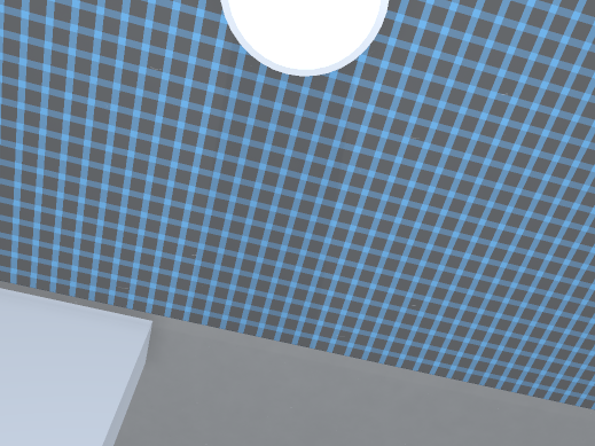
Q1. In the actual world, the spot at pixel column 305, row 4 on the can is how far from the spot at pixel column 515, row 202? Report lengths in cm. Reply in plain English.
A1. ~23.5 centimetres

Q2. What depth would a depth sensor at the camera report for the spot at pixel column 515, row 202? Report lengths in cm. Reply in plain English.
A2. Roughly 41.9 centimetres.

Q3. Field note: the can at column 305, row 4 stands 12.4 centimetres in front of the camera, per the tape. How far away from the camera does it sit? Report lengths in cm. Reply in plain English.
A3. Based on your figure, 12.4 centimetres.

